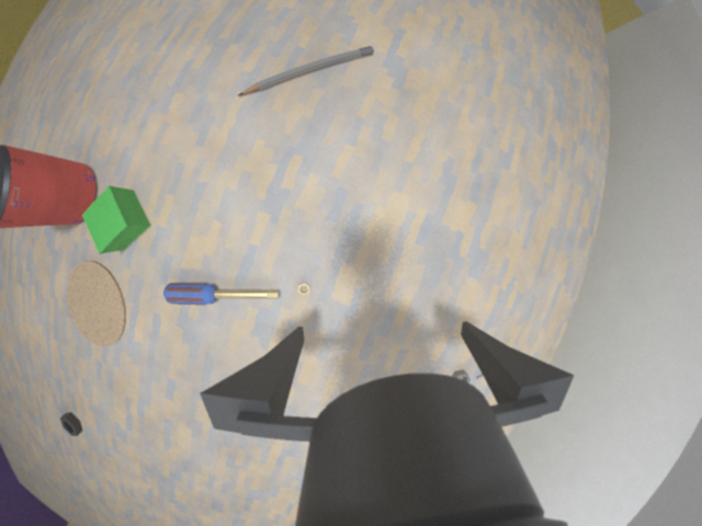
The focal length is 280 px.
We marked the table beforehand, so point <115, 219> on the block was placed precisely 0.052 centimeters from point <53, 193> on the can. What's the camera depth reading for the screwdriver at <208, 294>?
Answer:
21.7 centimeters
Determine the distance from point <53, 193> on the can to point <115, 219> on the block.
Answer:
It looks closer to 7.2 centimeters, so I'd double-check that 0.052 centimeters.
